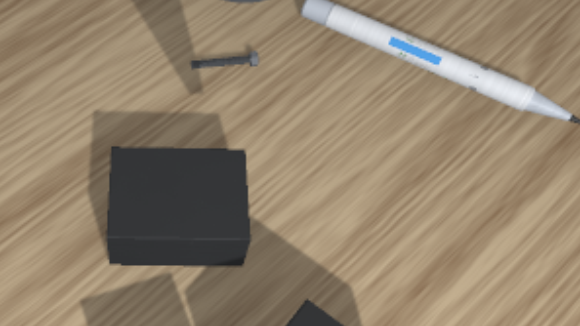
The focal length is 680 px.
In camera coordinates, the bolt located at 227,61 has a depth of 12.4 inches.
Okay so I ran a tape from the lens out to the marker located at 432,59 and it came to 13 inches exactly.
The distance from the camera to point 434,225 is 11.5 inches.
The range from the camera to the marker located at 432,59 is 13 inches.
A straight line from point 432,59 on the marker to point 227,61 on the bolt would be 3.6 inches long.
